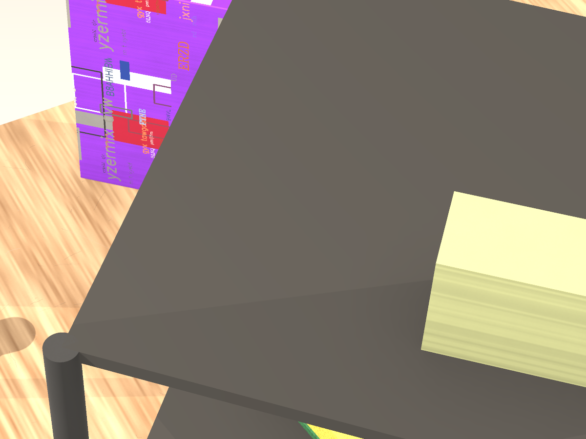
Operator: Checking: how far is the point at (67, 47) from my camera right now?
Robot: 105.8 in.
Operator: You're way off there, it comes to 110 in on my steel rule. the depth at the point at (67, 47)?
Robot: 110 in.
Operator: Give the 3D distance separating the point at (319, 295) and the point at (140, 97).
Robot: 22 in.
